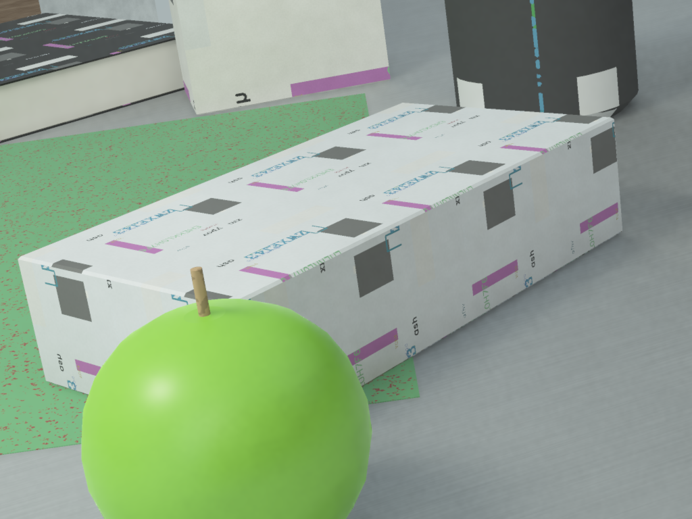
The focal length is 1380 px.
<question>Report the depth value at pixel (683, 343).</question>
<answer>approximately 0.374 meters</answer>
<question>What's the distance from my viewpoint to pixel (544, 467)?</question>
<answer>approximately 0.321 meters</answer>
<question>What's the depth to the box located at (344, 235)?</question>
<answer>approximately 0.373 meters</answer>
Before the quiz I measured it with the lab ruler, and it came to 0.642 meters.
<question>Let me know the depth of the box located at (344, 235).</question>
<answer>0.642 meters</answer>
